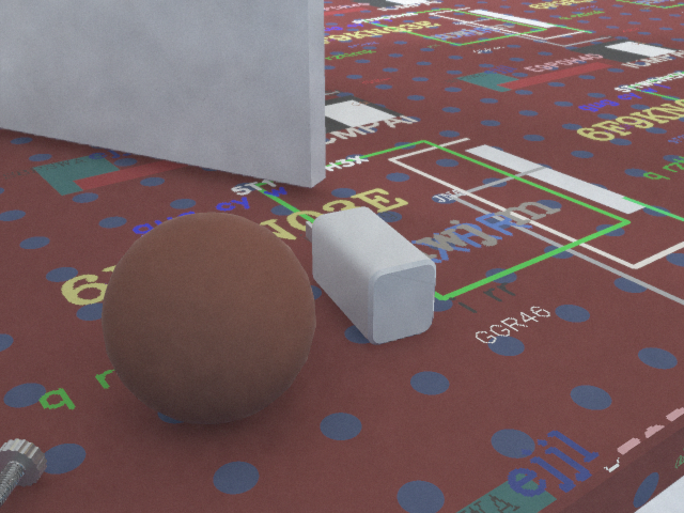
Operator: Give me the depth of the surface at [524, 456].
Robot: Approximately 20 cm
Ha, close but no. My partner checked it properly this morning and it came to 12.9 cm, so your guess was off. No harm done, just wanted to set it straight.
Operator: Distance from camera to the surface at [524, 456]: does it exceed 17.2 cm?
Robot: No
